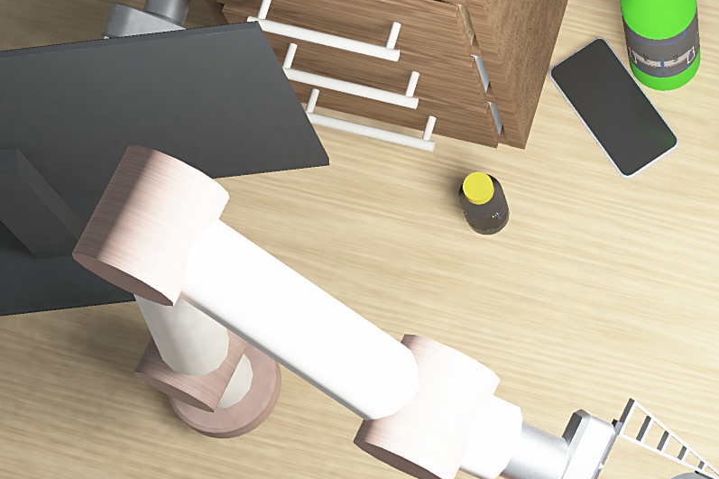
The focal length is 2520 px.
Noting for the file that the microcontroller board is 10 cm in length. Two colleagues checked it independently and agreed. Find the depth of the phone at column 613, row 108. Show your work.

True size ≈ 15.0 cm
Edge pixels: (574, 53), (654, 164)
Size in pixels = √((654 - 574)² + (164 - 53)²) = 137 px
Depth = focal length · true size / size in pixels = 2520 · 15.0 / 137 = 275.9 cm
